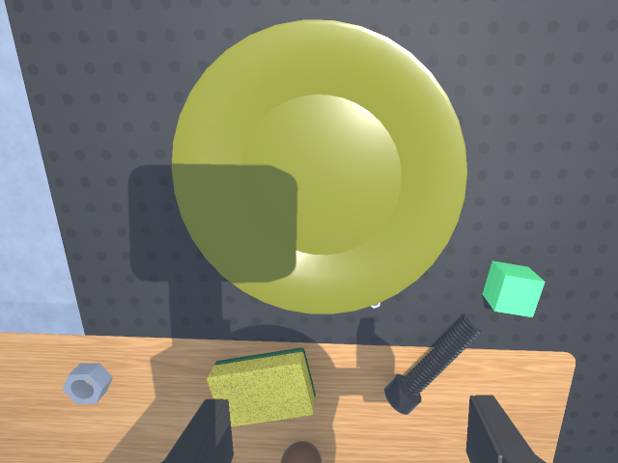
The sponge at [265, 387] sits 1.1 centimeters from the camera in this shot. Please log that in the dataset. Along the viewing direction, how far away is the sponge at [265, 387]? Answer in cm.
That 1.1 centimeters doesn't fit this picture. I'd estimate 35.4 centimeters.
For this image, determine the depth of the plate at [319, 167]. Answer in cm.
around 31.6 centimeters
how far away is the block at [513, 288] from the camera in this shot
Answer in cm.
around 29.9 centimeters
